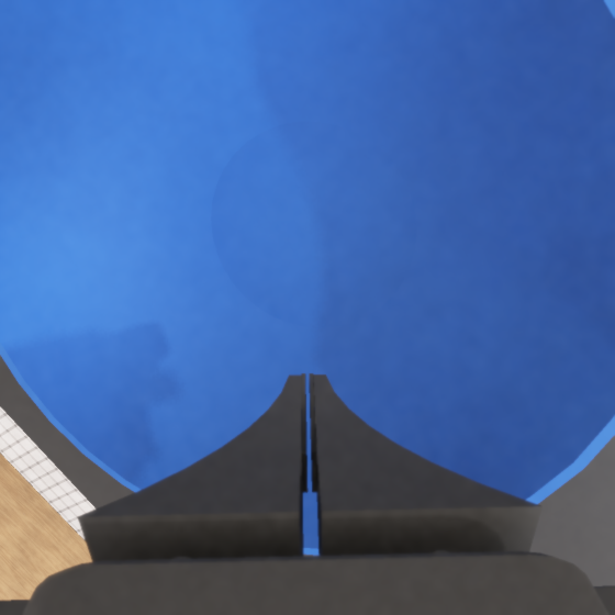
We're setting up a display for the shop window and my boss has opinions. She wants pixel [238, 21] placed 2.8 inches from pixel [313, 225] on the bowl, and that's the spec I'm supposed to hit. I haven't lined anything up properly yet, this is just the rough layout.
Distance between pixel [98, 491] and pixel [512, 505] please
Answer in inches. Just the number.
10.3

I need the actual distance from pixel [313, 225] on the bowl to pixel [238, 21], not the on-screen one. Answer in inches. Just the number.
2.6

